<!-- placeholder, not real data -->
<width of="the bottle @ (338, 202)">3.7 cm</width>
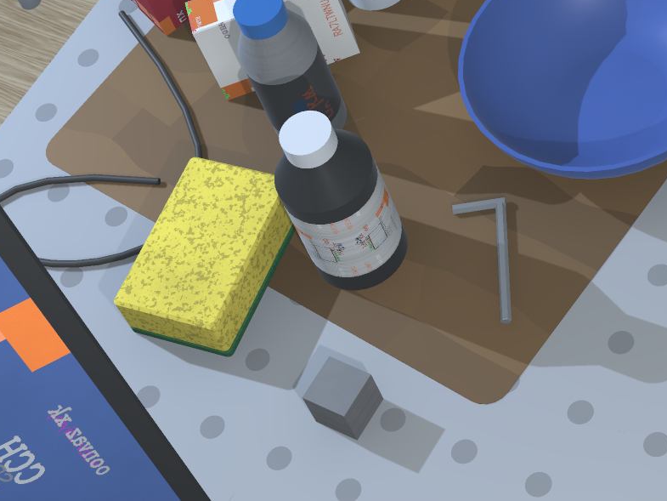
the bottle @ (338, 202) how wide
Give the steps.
Distance from the camera ≈ 117.3 cm
Endpoints: (292, 221), (380, 177)
Size in the image = sqrt((380 - 292)^2 + (221 - 177)^2) = 98 px
Focal length ≈ 2080 px
Actual size = distance from the camera * size in the image / focal length = 117.3 * 98 / 2080 = 5.5 cm
